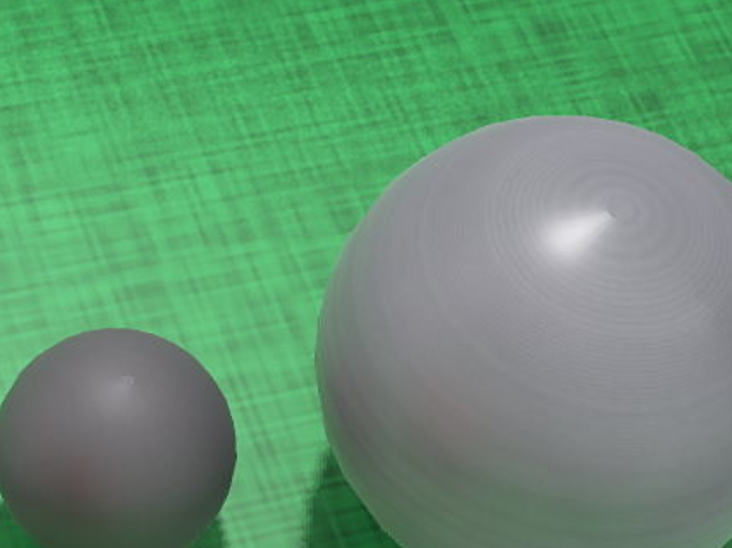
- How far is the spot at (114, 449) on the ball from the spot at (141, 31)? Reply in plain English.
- It comes to 10.5 cm.
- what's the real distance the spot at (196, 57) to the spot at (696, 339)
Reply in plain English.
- It's about 12.5 cm.
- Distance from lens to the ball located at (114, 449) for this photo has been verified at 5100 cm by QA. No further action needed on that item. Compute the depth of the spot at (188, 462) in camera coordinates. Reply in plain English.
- The depth is 36 cm.
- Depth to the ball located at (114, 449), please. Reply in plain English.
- 5100 cm can't be right. It looks like about 35.6 cm.
